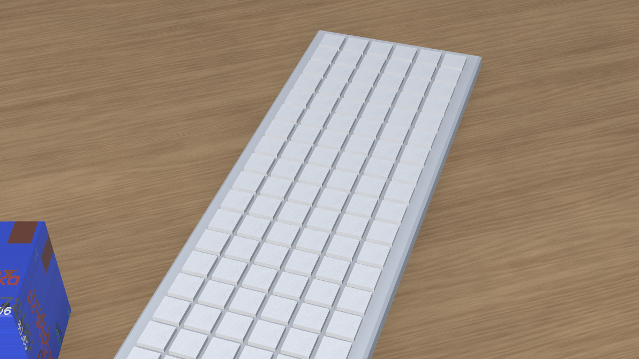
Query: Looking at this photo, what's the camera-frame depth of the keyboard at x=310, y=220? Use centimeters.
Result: 58.5
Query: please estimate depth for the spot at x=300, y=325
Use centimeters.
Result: 52.3
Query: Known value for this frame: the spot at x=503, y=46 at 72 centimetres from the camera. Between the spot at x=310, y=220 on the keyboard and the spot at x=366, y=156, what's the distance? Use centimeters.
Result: 7
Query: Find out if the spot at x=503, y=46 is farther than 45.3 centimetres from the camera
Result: yes
